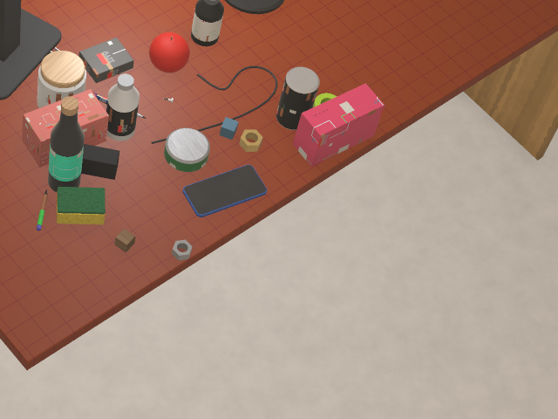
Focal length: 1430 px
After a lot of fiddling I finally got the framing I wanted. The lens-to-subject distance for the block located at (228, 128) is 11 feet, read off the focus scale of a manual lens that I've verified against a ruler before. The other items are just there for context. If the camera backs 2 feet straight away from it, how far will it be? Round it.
13 feet
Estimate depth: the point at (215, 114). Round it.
About 11 feet
